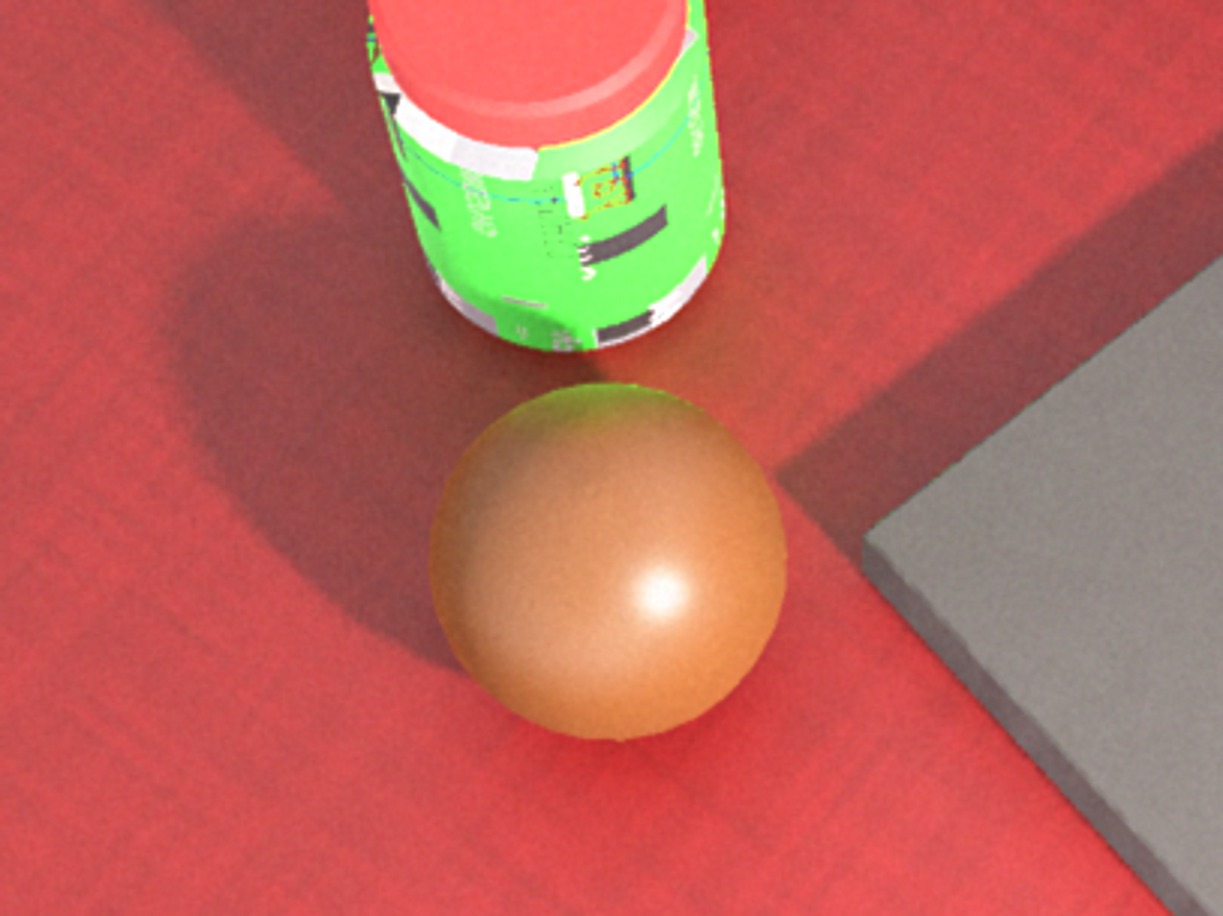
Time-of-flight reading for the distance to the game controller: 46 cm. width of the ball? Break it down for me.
Depth ≈ 65.1 cm
Opposite edges: (428, 561), (785, 561)
Span in the image = 785 - 428 = 357 px
Focal length ≈ 3550 px
Physical span = depth * span in the image / focal length = 65.1 * 357 / 3550 = 6.5 cm
